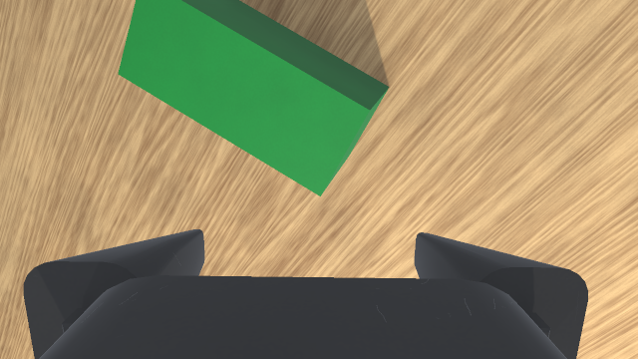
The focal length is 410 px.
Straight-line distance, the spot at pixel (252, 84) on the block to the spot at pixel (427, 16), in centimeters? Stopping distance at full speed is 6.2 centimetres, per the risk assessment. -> It's about 9.3 centimetres.
